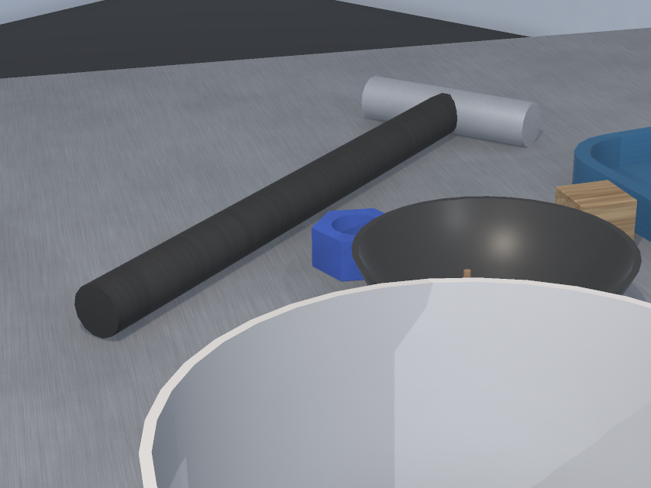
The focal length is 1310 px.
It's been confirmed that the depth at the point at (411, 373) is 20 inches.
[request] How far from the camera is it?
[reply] 20 inches
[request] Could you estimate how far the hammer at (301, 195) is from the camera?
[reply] 33 inches
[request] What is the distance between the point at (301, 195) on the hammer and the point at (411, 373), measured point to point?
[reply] 13.5 inches
